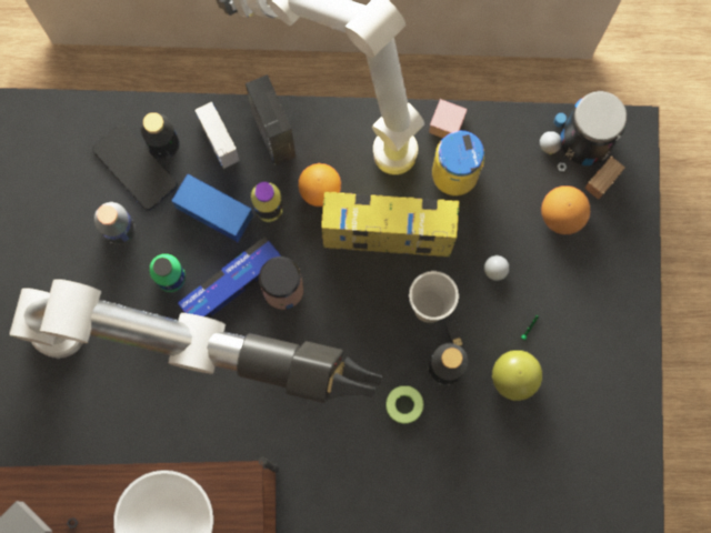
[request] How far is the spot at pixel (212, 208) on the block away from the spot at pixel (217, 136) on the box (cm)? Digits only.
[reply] 12
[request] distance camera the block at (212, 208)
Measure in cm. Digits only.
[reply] 222
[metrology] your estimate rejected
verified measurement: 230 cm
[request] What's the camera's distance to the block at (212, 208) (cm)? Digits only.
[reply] 230
